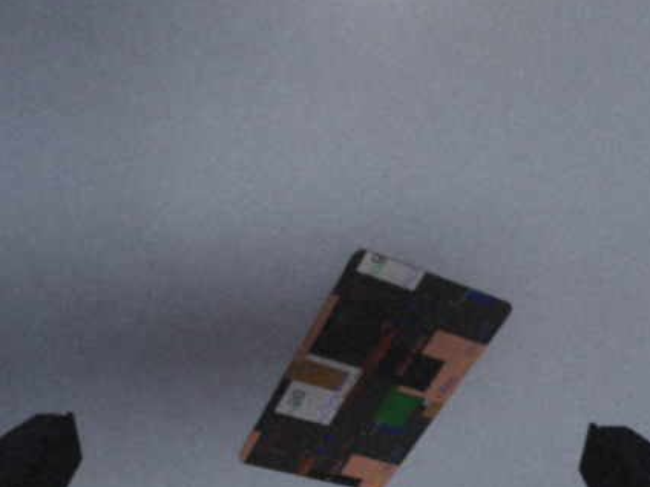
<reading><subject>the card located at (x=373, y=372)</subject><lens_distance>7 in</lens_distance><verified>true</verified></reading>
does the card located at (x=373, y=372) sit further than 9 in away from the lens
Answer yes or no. No
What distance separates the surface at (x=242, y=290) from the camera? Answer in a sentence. The camera sees the surface at (x=242, y=290) at a depth of 6.2 in.
